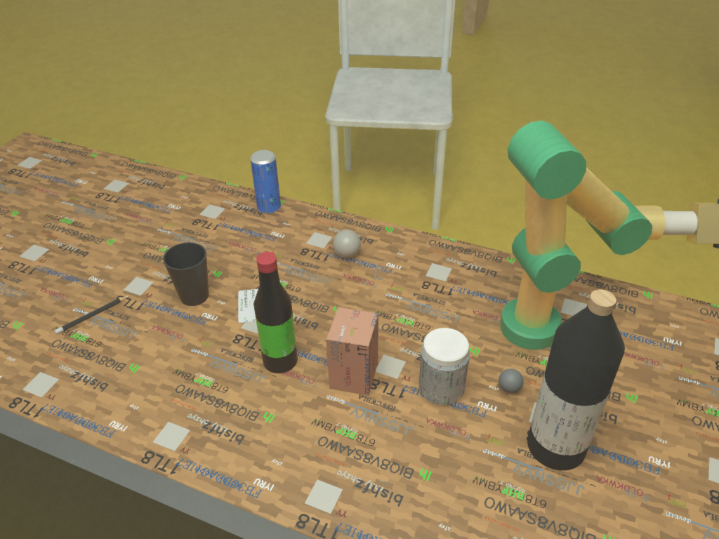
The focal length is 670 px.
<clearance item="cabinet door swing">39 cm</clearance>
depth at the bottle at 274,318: 105 cm.
